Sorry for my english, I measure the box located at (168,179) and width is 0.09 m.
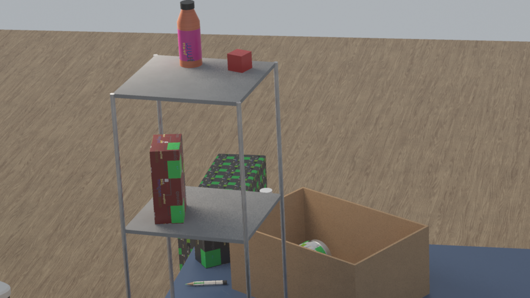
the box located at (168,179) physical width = 0.09 m
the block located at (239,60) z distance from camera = 4.83 m
